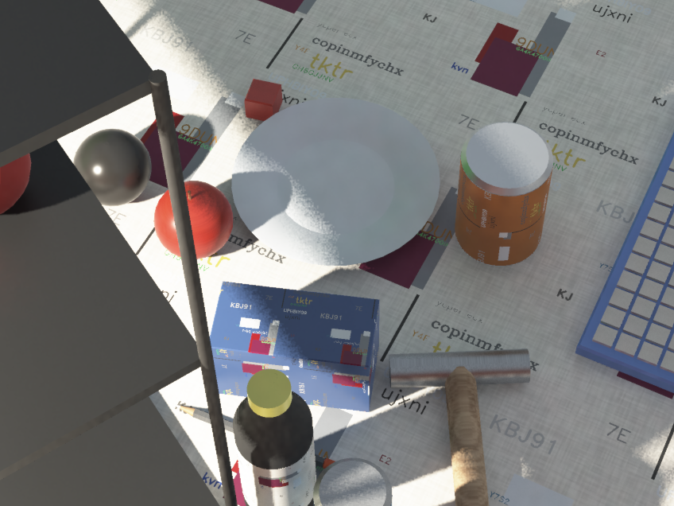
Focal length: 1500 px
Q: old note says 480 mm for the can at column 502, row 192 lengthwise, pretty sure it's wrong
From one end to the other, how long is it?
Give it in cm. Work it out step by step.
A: Distance from the camera ~ 123.5 cm
Edge pixels: (498, 266), (510, 121)
Size in pixels = sqrt((510 - 498)**2 + (266 - 121)**2) = 145 px
Real size = distance from the camera * size in pixels / focal length = 123.5 * 145 / 1500 = 11.9 cm
